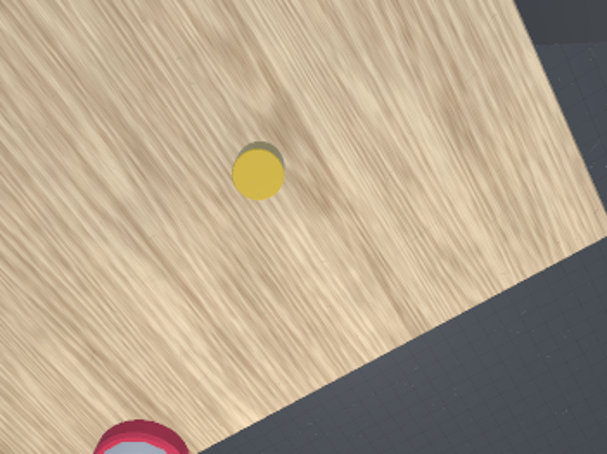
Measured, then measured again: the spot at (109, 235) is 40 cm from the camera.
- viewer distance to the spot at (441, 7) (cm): 35.8
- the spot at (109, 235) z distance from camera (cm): 40
